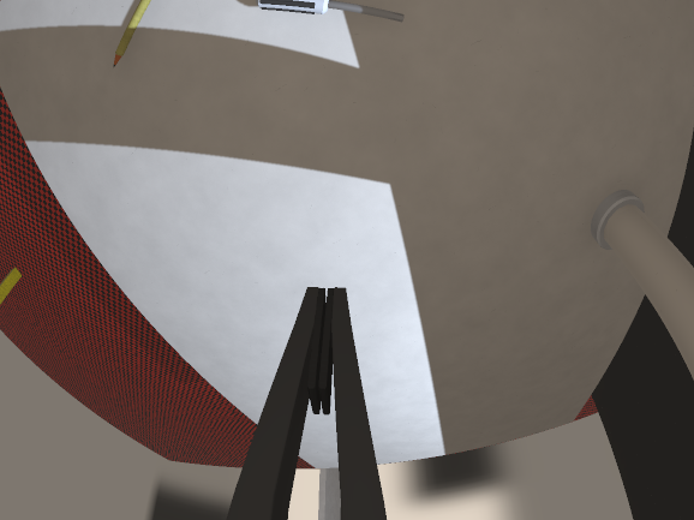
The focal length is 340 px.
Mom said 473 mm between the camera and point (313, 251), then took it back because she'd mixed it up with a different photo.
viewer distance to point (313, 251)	411 mm
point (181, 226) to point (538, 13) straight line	462 mm
